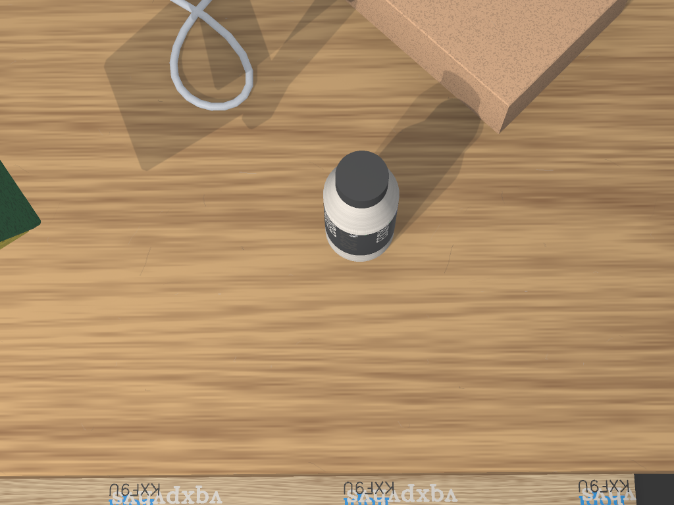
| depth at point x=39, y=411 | 0.648 meters |
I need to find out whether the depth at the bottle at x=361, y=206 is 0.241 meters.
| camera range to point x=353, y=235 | 0.616 meters |
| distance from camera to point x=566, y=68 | 0.708 meters |
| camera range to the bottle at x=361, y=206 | 0.587 meters |
